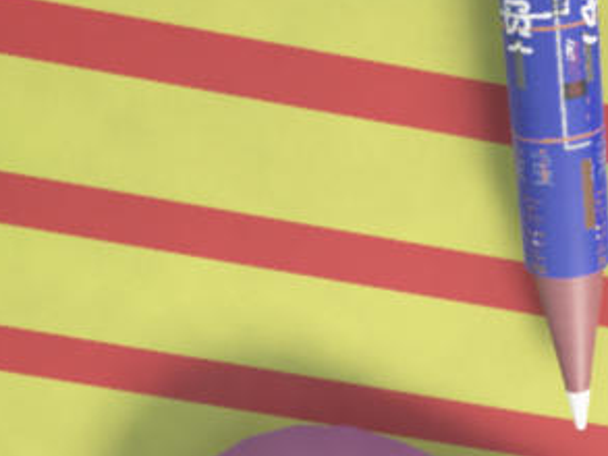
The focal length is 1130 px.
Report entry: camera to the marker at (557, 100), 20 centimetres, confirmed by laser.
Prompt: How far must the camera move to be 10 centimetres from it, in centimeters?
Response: 10 centimetres

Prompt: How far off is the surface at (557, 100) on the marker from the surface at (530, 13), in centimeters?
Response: 1.6 centimetres

